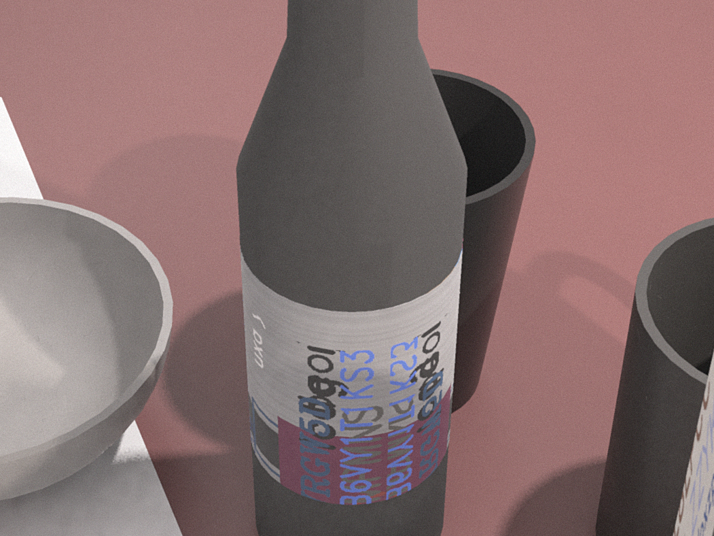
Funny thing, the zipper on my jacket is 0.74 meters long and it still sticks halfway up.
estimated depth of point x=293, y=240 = 0.383 meters
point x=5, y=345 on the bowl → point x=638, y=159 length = 0.265 meters
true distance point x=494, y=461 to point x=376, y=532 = 0.07 meters
